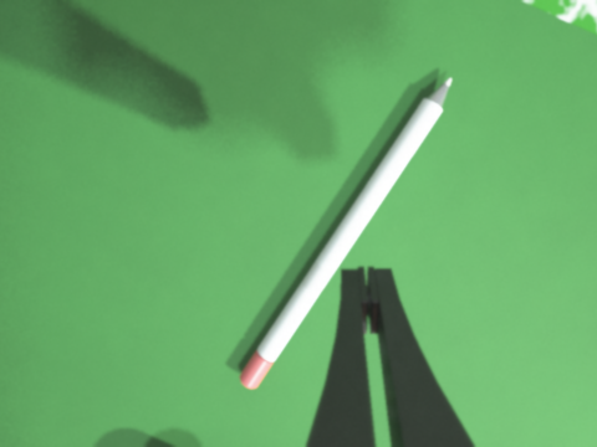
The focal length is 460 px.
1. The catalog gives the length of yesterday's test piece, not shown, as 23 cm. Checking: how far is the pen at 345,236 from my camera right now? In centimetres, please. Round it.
Somewhere near 18 cm.
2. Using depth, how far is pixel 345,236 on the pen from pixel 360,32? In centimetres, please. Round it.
approx 8 cm
